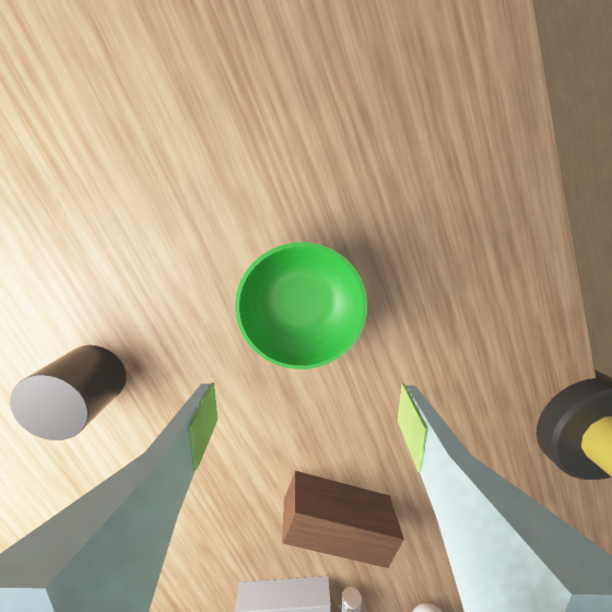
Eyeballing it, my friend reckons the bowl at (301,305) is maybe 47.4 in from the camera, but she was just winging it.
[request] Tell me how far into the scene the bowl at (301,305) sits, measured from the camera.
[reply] Approximately 9.5 in.
